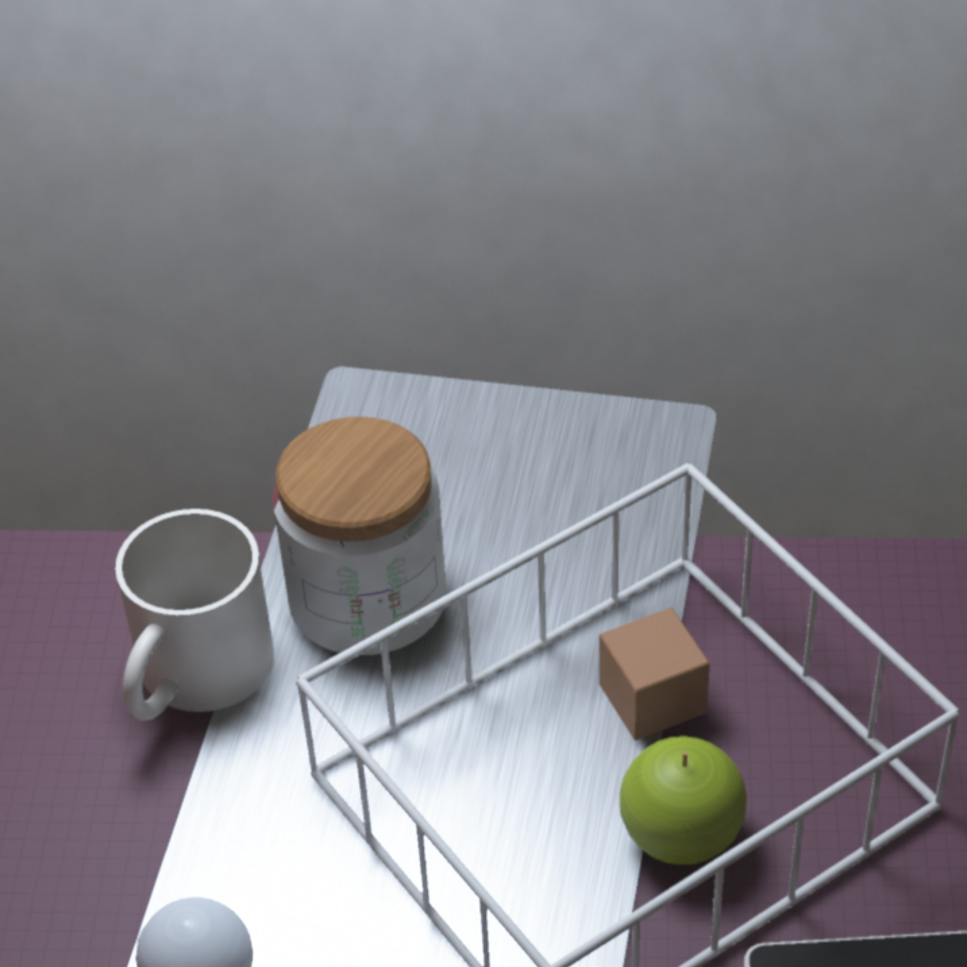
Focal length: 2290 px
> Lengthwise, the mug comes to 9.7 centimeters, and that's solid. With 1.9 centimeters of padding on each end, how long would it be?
13.5 centimeters
